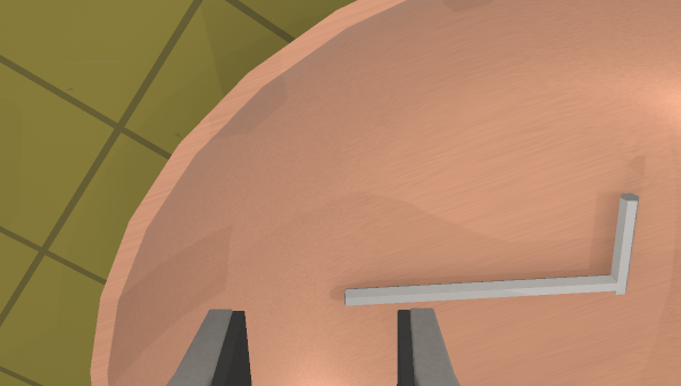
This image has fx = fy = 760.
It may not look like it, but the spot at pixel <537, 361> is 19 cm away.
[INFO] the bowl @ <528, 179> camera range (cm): 17
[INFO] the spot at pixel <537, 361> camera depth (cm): 19
